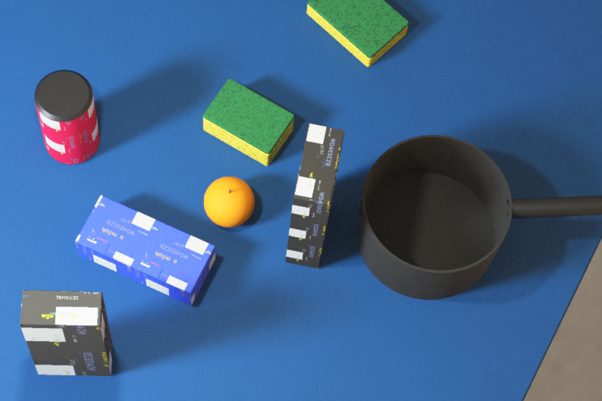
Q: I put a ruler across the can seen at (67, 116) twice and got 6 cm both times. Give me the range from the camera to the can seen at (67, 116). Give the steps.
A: Real size ≈ 6.0 cm (from the question)
Opposite edges: (40, 123), (95, 110)
Size in pixels = √((95 − 40)² + (123 − 110)²) = 57 px
Focal length ≈ 1500 px
Depth = focal length × real size ÷ size in pixels = 1500 × 6.0 ÷ 57 = 157.9 cm
